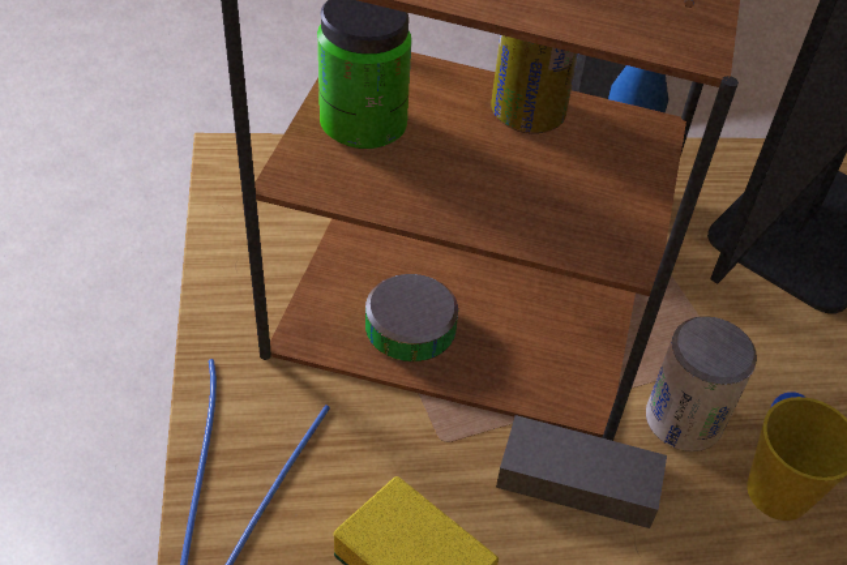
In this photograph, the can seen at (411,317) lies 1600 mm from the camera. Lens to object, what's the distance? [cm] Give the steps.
Depth: about 160.0 cm (your figure)
Answer: 160.0 cm
